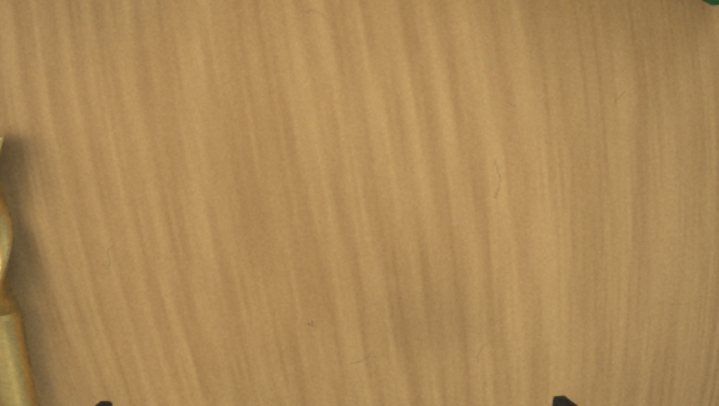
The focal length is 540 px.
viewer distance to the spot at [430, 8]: 0.116 metres.
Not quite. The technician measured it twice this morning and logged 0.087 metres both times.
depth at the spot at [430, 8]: 0.087 metres.
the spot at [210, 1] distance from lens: 0.083 metres.
